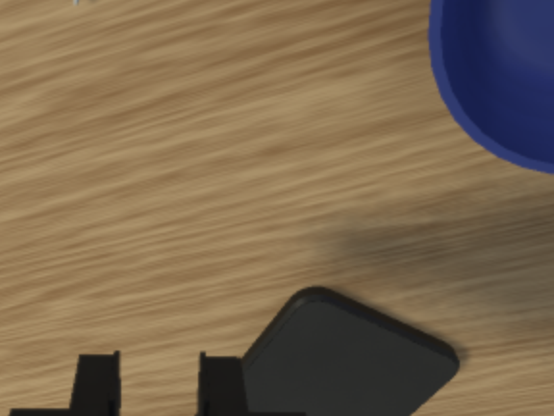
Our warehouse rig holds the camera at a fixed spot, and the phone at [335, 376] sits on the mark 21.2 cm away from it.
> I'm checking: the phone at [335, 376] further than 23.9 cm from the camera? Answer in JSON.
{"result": false}
